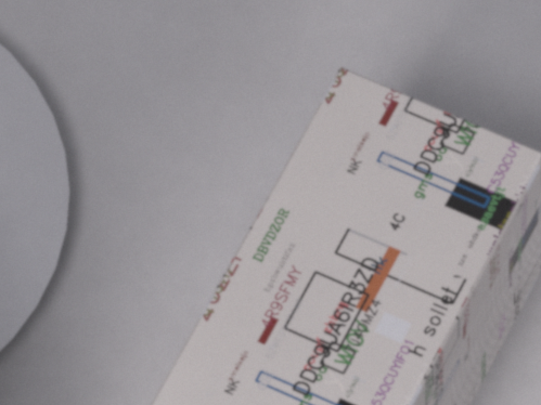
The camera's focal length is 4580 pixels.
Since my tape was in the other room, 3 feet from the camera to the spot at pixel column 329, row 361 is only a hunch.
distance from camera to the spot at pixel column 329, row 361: 4 feet
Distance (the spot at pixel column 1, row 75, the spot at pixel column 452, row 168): 0.5 feet
